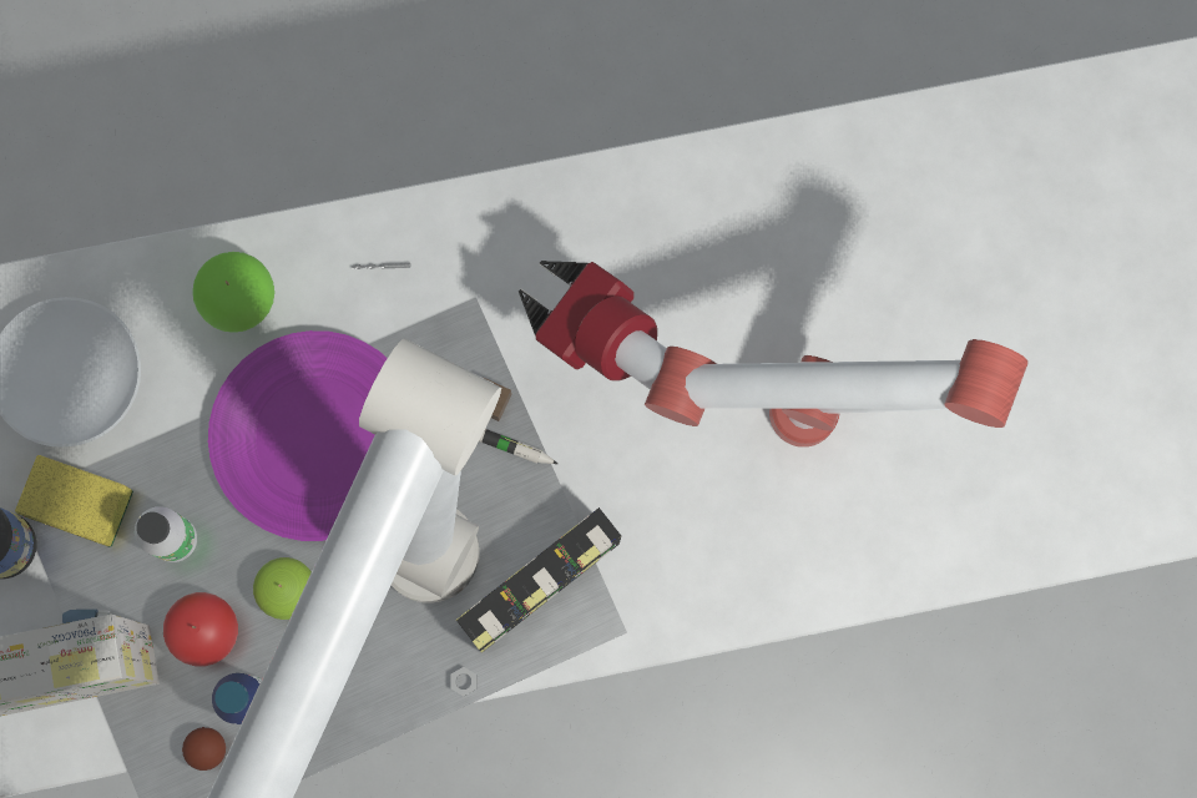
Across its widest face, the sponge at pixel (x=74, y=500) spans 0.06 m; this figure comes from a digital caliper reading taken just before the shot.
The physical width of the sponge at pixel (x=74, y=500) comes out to 0.06 m.
